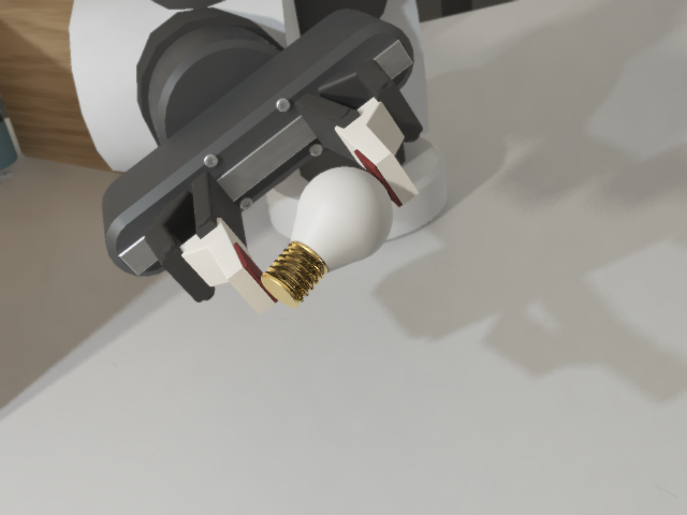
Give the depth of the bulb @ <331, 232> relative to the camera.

approx. 22 centimeters

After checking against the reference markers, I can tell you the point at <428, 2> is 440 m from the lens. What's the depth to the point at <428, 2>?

That 440 m doesn't fit this picture. I'd estimate 435 centimeters.

